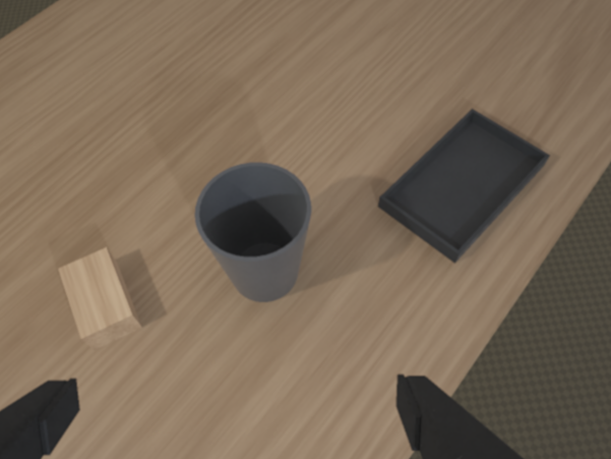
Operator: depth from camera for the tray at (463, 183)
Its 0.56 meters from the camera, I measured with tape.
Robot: 0.56 meters.
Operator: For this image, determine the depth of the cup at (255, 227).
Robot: Around 0.51 meters.
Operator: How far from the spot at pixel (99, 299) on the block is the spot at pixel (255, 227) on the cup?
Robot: Around 0.15 meters.
